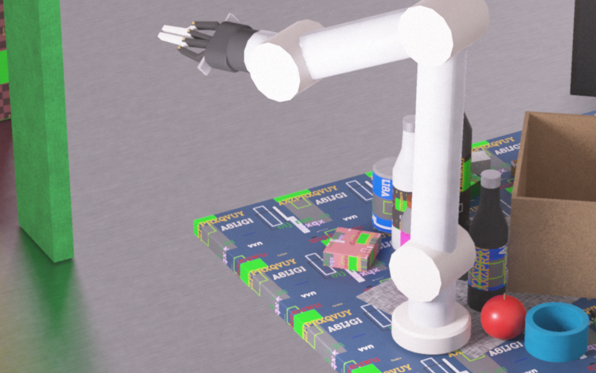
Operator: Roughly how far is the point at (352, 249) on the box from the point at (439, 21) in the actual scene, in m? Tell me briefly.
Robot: 0.61 meters
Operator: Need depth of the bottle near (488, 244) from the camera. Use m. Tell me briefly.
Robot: The depth is 3.85 meters.
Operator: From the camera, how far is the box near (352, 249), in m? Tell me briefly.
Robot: Roughly 4.03 meters from the viewpoint.
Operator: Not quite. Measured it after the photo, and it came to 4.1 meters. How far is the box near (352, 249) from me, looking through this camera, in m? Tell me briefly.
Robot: Based on your figure, 4.1 meters.
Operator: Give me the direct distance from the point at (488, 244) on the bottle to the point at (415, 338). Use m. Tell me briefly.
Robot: 0.19 meters
